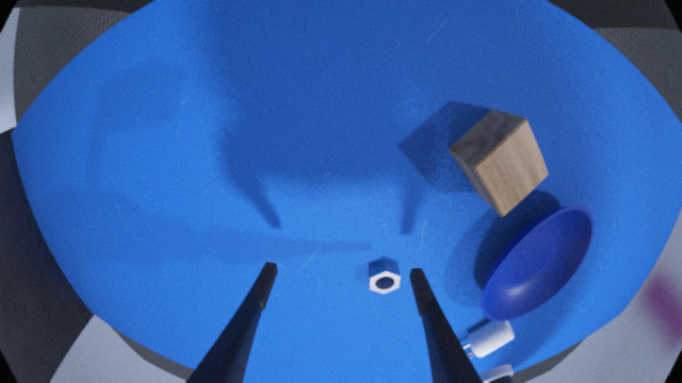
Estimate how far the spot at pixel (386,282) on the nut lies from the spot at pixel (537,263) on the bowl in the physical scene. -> Looks like 13.4 cm.
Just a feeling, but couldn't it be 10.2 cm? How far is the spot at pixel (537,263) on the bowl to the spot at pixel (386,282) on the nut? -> The distance is about 13.4 cm.
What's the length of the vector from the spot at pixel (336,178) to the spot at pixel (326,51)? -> They're about 6.4 cm apart.
